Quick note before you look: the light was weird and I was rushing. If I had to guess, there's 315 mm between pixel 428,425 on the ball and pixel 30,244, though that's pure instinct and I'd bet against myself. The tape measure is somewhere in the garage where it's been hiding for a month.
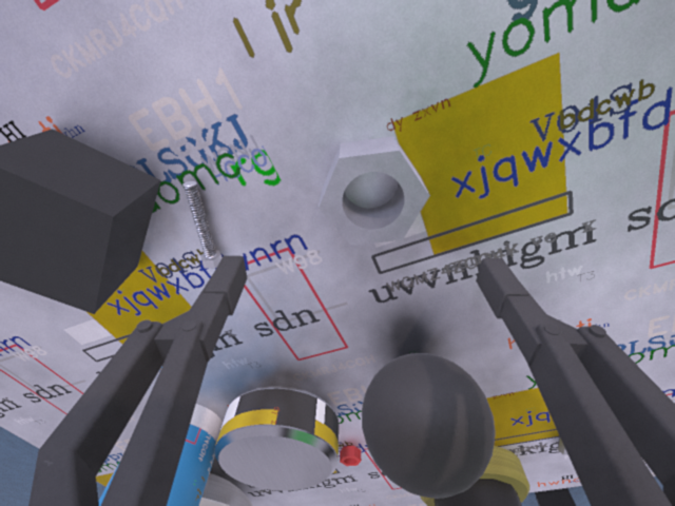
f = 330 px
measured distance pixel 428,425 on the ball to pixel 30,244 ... 185 mm.
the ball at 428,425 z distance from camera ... 155 mm.
